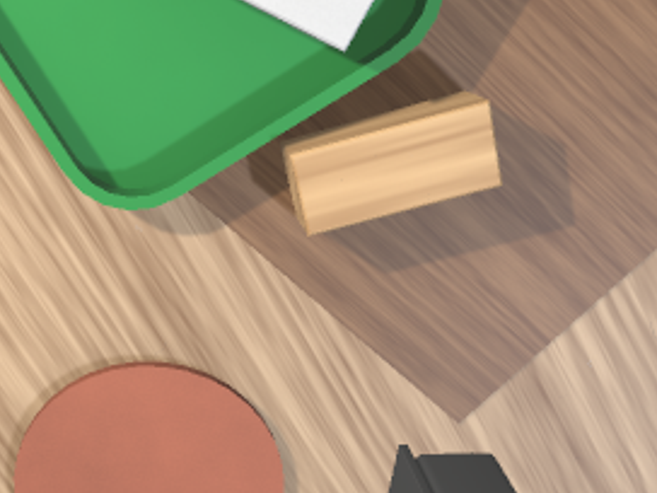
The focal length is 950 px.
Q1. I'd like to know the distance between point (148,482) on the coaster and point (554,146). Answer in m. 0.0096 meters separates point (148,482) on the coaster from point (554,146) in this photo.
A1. I think there's been a mix-up: it looks like 0.152 meters, not 0.0096 meters.

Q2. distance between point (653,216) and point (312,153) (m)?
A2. 0.103 meters

